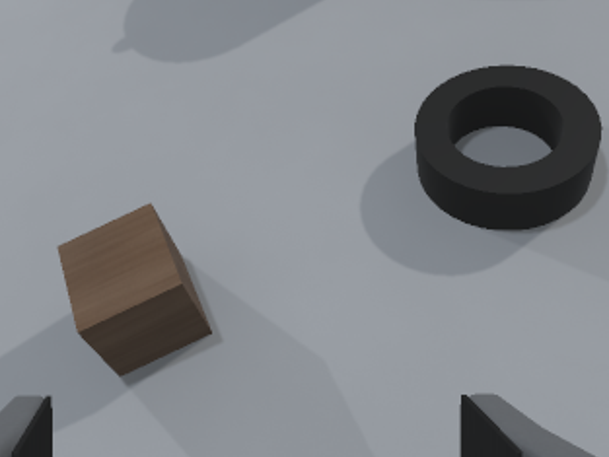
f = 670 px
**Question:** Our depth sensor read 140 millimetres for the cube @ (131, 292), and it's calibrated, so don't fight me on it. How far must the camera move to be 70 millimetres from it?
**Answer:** 70 millimetres

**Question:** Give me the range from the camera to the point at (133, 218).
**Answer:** ~151 millimetres

